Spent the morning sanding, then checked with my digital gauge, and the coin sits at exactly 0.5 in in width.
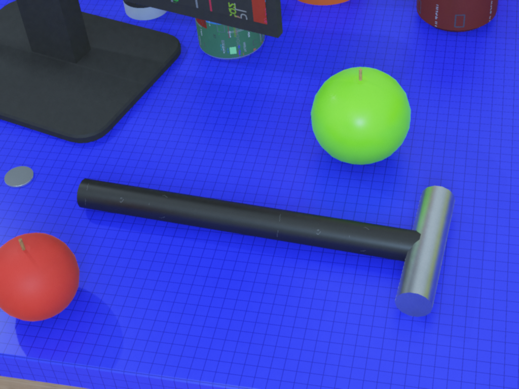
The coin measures 0.5 in across.
